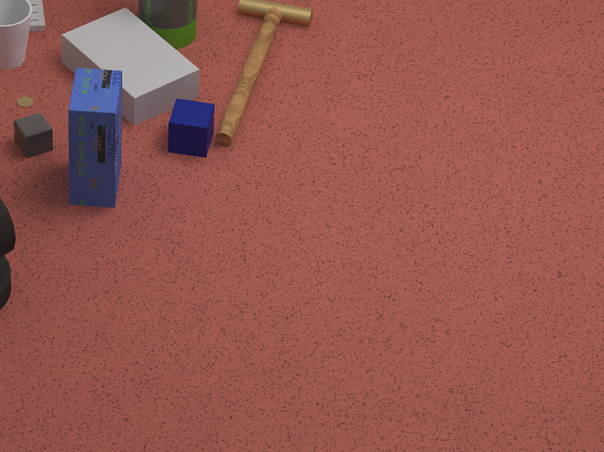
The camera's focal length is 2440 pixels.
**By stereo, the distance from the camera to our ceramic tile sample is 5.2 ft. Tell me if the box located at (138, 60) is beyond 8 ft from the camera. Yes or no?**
Yes.

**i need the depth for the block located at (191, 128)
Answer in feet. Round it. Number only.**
11

